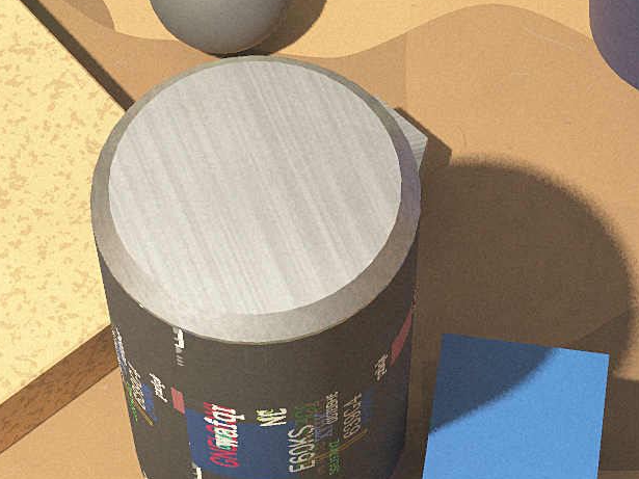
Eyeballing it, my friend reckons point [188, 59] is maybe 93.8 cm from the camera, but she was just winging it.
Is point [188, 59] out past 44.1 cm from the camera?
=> yep
